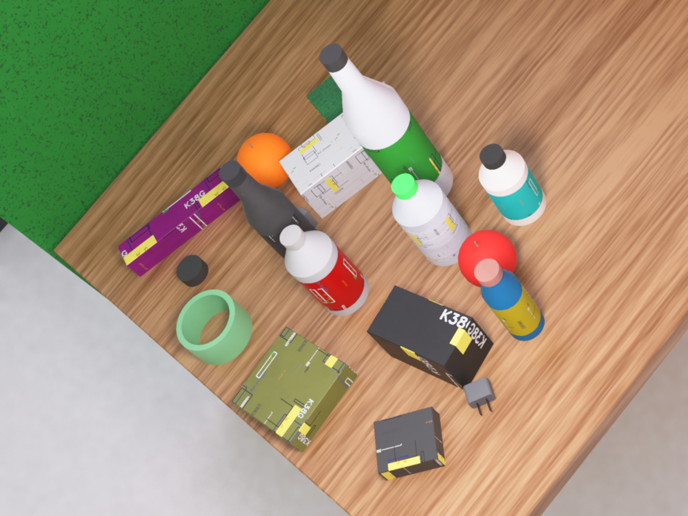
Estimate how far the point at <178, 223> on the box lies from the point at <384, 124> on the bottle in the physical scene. about 1.4 feet
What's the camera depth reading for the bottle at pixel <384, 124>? about 5 feet
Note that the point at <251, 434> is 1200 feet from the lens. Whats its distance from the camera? I think there's been a mix-up: it looks like 7.9 feet, not 1200 feet.
